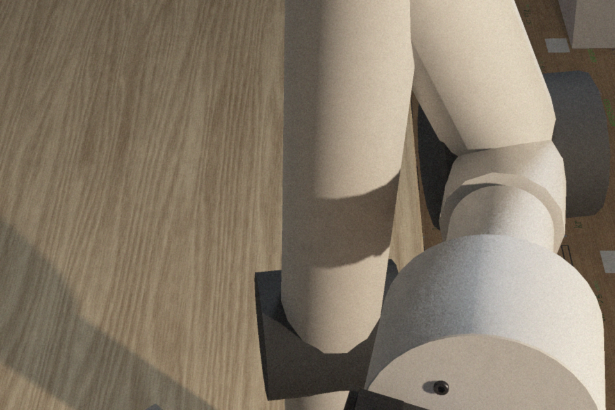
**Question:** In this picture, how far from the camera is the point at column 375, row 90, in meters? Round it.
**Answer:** It's roughly 0.5 meters from the lens.

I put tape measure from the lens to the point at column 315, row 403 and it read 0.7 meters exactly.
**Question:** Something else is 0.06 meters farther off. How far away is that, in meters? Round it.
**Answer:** That comes to 0.76 meters.

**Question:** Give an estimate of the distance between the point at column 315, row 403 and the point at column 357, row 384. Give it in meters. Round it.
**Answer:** It comes to 0.03 meters.

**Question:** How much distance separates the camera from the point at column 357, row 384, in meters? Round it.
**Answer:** 0.69 meters from the camera.

